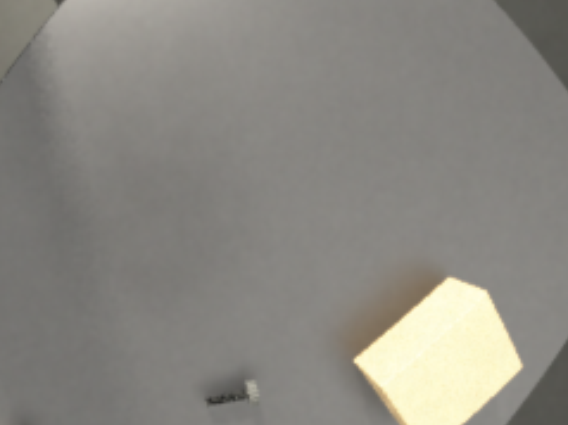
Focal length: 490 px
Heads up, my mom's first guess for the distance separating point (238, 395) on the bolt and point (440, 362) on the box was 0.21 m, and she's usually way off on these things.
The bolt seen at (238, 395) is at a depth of 0.32 m.
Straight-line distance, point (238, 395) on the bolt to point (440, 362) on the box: 0.14 m.
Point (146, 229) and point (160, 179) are 0.03 m apart.
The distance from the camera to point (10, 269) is 0.29 m.
